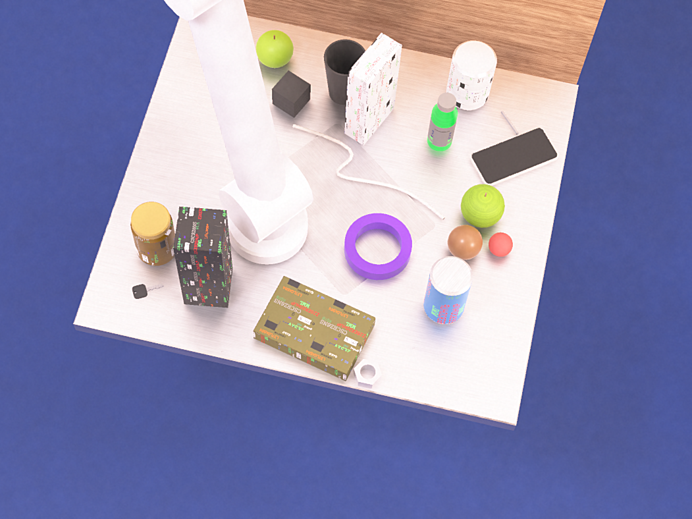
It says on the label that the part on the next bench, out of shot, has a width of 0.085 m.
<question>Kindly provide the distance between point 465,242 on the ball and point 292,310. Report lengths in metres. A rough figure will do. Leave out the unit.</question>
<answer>0.3</answer>
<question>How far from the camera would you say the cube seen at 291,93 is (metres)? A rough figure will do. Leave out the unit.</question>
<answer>2.3</answer>
